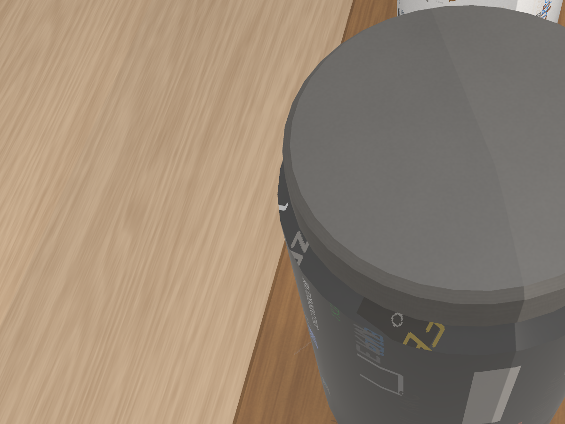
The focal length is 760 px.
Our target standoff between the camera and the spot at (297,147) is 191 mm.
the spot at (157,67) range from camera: 1469 mm
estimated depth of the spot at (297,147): 172 mm
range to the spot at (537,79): 173 mm
